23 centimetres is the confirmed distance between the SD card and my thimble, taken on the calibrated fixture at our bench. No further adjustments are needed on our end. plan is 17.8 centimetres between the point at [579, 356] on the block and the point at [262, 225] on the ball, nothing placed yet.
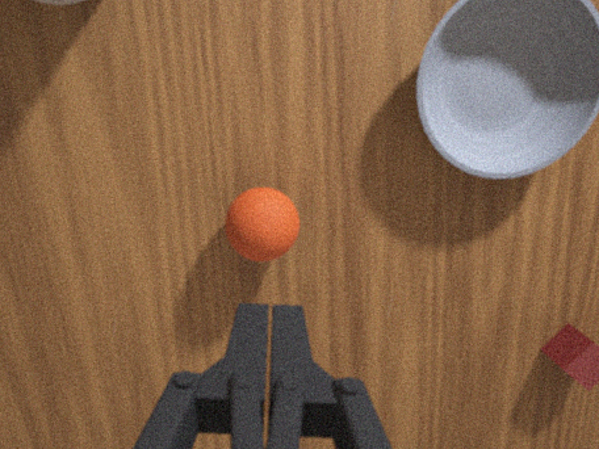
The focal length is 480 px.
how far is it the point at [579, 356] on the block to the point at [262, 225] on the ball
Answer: I'd say 22.7 centimetres.
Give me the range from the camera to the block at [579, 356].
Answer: Looks like 31.7 centimetres.
